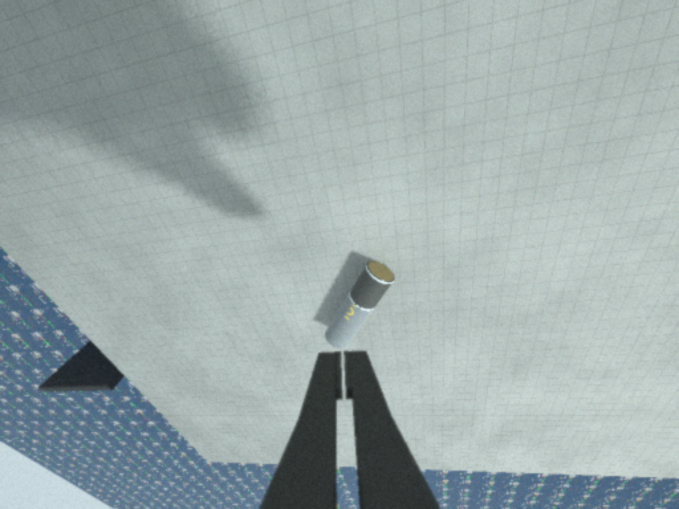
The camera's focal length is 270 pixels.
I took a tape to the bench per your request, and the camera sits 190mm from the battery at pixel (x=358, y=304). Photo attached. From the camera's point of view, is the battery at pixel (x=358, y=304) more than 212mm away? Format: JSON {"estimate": false}
